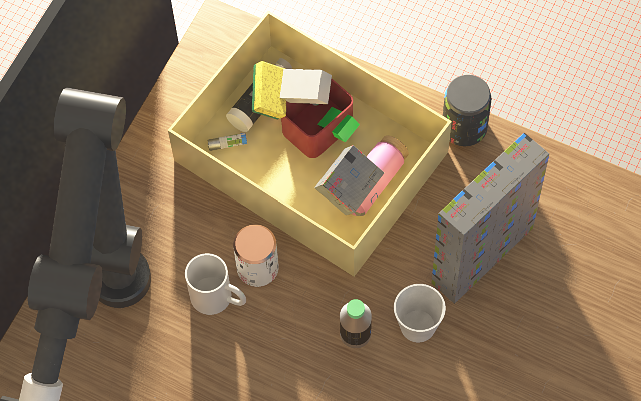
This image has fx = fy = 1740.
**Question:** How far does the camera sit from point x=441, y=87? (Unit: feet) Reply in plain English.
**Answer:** The camera is 13.3 feet from point x=441, y=87.

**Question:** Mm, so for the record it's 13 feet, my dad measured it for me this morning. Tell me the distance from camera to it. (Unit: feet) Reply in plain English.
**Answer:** 13 feet, as you mentioned.

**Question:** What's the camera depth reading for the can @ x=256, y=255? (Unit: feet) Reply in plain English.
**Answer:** 9.6 feet from the camera.

